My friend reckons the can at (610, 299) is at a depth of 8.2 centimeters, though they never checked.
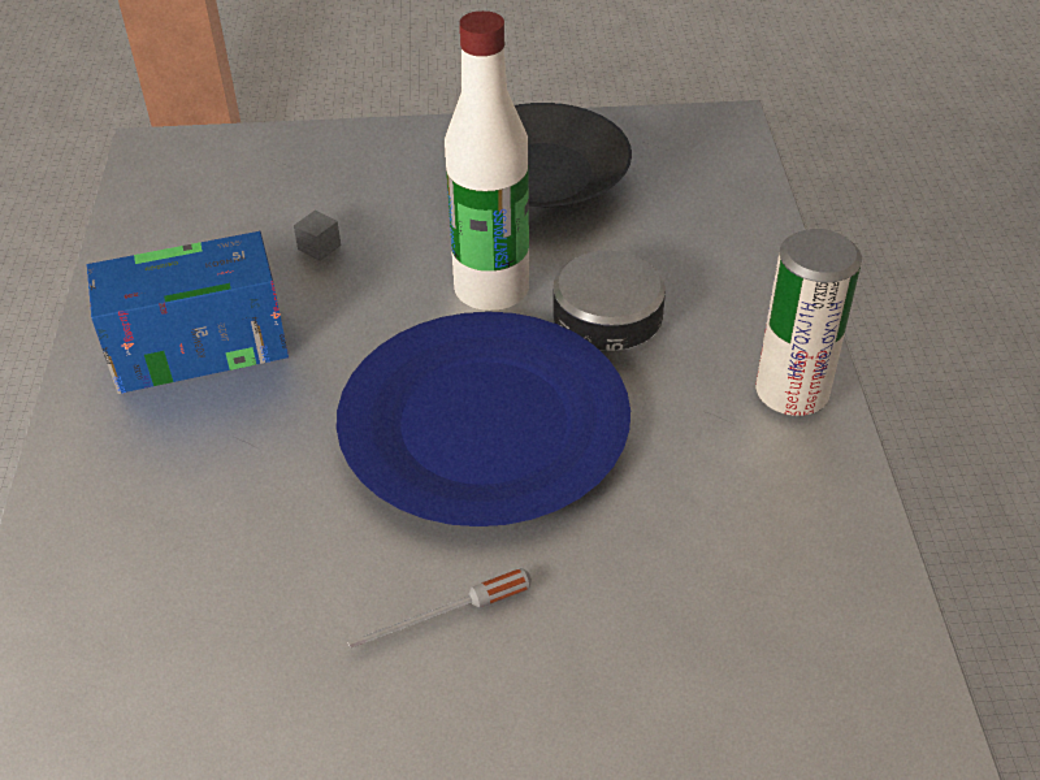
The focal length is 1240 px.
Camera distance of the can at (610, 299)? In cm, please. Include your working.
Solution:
True span: about 8.2 cm
Edge pixels: (553, 300), (663, 300)
Span in pixels = 663 - 553 = 110 px
Depth = focal length * true span / span in pixels = 1240 * 8.2 / 110 = 92.4 cm
